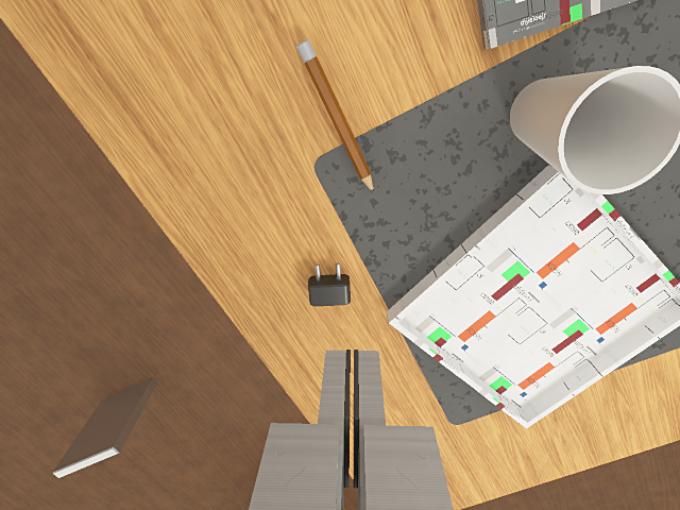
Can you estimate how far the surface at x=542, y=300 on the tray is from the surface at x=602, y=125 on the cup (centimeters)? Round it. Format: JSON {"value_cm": 18}
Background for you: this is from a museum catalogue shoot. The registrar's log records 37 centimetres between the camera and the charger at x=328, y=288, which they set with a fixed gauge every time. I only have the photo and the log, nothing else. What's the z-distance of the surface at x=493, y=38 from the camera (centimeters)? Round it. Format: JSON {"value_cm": 29}
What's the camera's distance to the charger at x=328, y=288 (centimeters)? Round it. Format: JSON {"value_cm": 37}
